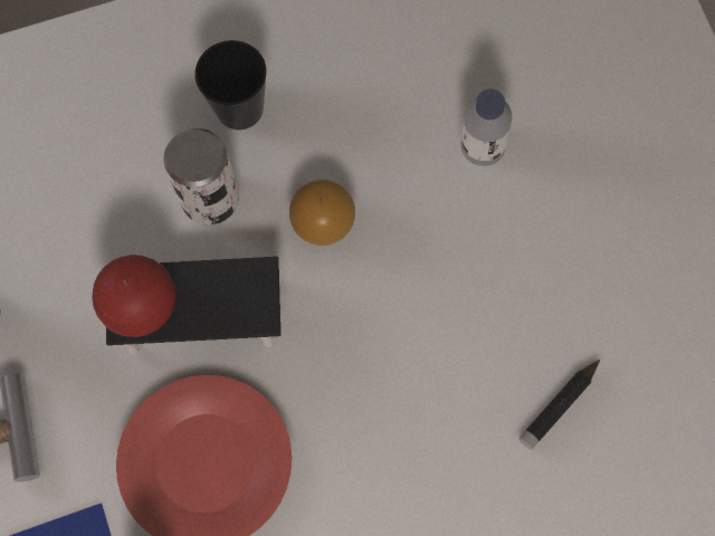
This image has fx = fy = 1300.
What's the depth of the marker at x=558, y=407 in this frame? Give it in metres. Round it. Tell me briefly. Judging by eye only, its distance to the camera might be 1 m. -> Looks like 1.4 m.
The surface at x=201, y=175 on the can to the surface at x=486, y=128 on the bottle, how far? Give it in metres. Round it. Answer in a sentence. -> The distance is about 0.3 m.
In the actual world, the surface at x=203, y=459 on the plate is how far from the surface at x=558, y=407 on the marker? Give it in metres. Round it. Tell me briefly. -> Estimated: 0.4 m.
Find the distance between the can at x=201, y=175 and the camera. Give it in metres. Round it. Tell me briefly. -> Roughly 1.3 m.
